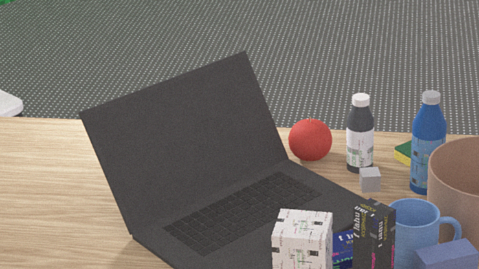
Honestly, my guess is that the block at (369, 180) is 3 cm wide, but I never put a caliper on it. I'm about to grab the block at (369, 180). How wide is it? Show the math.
Distance ≈ 158.9 cm
Edges: (359, 179), (380, 179)
Span in the image = 380 - 359 = 21 px
Focal length ≈ 900 px
True span = distance × span in the image / focal length = 158.9 × 21 / 900 = 3.7 cm
